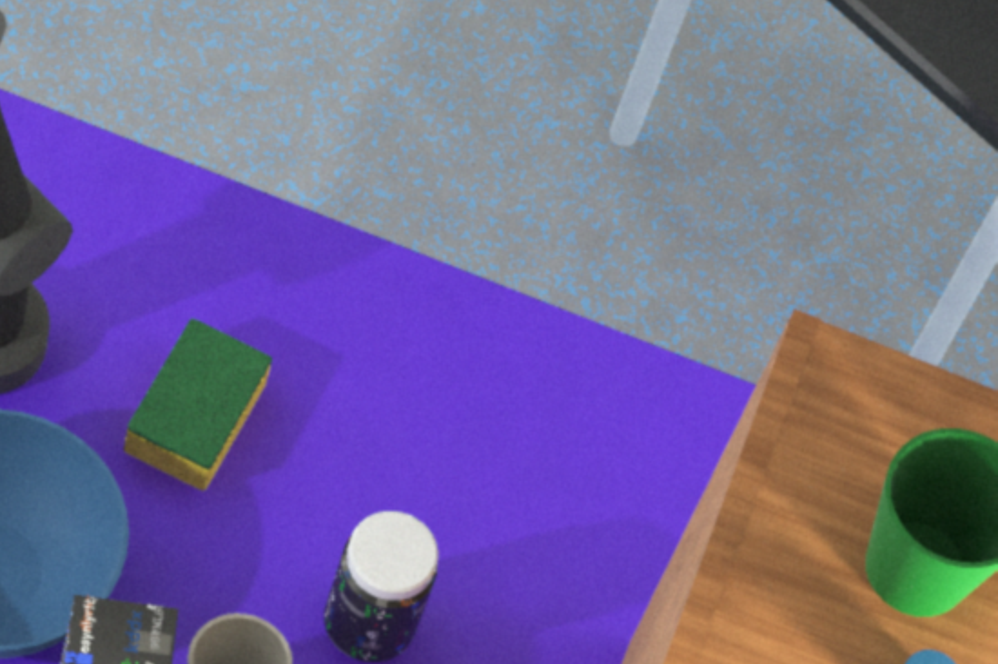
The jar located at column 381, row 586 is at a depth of 2.49 metres.
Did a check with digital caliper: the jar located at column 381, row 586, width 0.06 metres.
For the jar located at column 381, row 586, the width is 0.06 metres.
